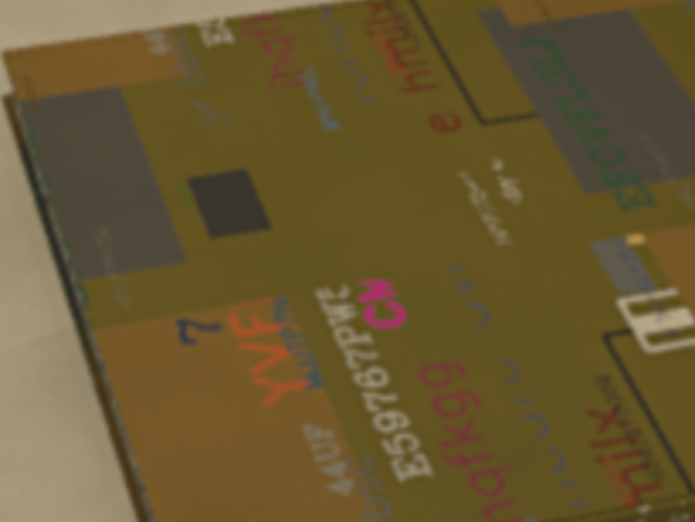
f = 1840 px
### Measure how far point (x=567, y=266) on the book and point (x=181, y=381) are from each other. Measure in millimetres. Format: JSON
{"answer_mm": 79}

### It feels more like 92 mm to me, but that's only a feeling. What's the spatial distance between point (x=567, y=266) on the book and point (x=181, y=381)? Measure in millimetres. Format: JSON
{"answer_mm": 79}

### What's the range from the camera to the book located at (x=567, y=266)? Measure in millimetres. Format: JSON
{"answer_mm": 352}

